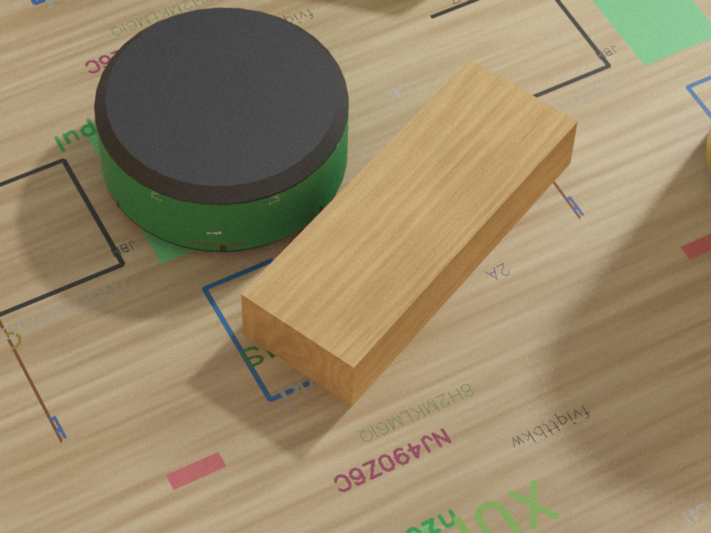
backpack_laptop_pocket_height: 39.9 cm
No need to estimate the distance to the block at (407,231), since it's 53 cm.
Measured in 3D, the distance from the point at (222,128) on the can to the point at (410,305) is 6.9 cm.
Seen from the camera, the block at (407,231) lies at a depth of 53 cm.
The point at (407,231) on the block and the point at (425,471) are 6.3 cm apart.
